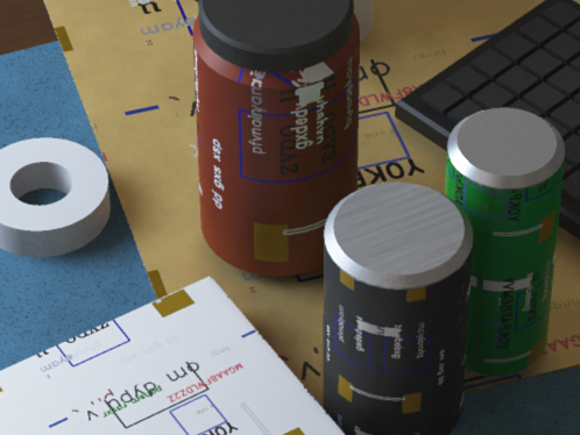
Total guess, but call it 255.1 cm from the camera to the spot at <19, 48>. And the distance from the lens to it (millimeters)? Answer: It's 2774 mm away.
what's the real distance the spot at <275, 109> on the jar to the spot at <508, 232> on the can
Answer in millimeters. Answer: It's about 125 mm.
